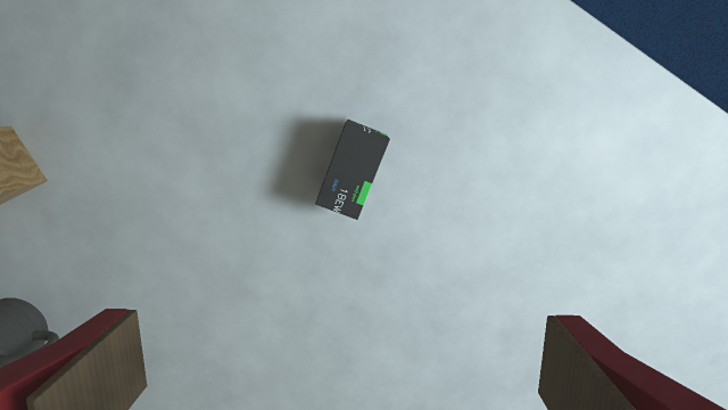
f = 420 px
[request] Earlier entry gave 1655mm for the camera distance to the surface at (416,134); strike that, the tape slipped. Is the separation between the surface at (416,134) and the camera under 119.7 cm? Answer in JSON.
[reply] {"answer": true}
